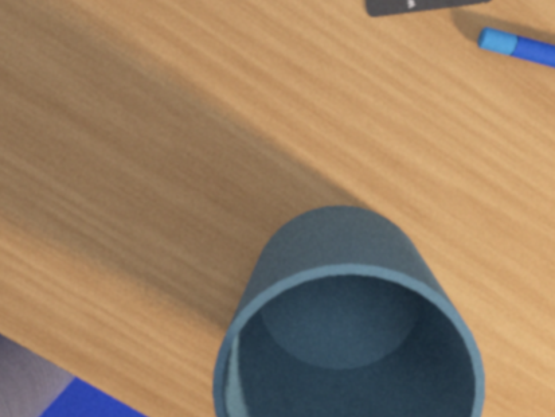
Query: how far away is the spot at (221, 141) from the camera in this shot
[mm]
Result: 235
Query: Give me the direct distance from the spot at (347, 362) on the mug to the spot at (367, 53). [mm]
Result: 145
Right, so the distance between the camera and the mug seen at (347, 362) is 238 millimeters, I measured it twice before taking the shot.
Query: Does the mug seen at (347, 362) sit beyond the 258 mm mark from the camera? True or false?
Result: False.
